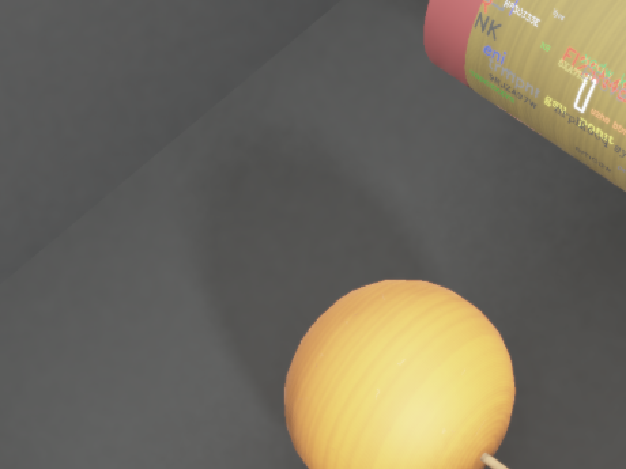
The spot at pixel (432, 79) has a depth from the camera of 50.6 centimetres.
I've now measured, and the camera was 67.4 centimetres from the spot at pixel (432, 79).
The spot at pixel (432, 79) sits 67.4 centimetres from the camera.
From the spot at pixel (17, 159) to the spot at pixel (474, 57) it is 18 centimetres.
